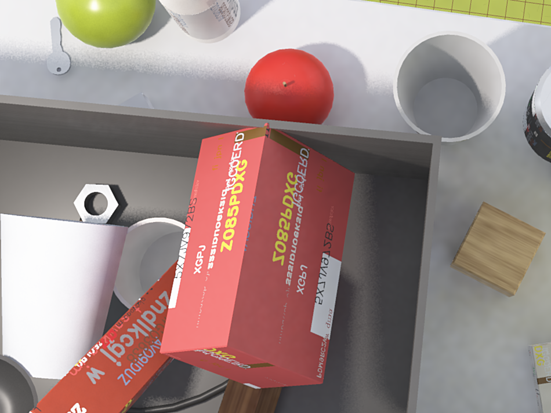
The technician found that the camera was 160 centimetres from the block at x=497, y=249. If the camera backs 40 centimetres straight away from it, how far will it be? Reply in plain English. That comes to 200 centimetres.
